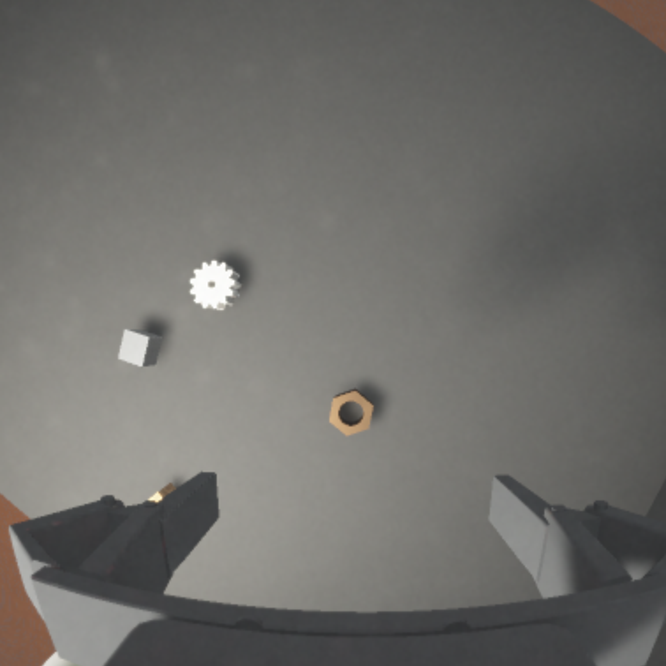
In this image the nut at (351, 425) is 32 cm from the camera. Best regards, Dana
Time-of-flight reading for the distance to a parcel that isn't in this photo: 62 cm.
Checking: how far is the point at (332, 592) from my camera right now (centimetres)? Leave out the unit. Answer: 33.2
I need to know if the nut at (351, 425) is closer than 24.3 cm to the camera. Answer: no
